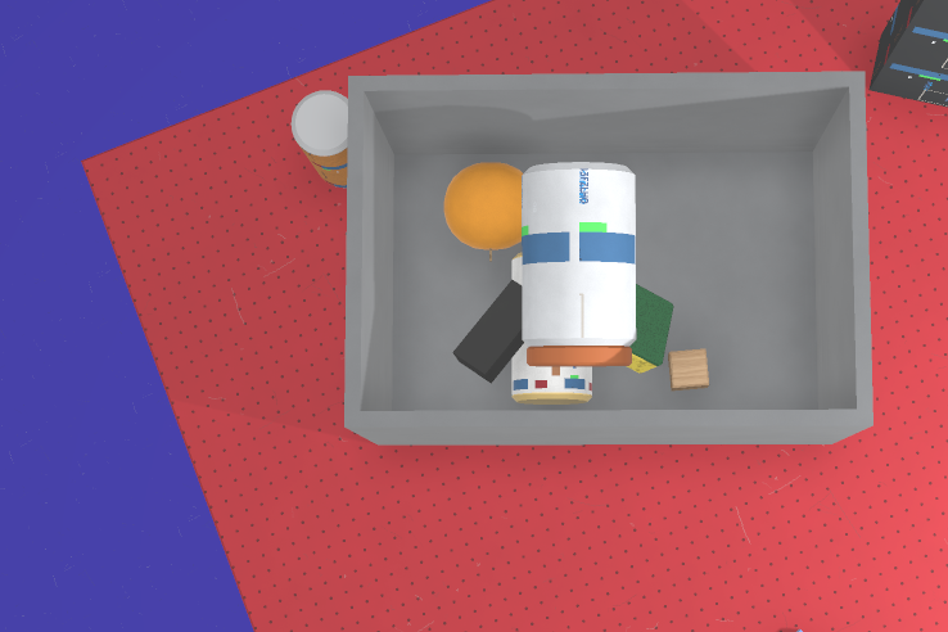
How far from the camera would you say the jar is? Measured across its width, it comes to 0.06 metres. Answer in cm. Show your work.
Real size: about 6.0 cm (given)
Endpoints: (522, 263), (635, 263)
Size in pixels = 635 - 522 = 113 px
Focal length: about 1830 px
Depth = focal length * real size / size in pixels = 1830 * 6.0 / 113 = 97.2 cm
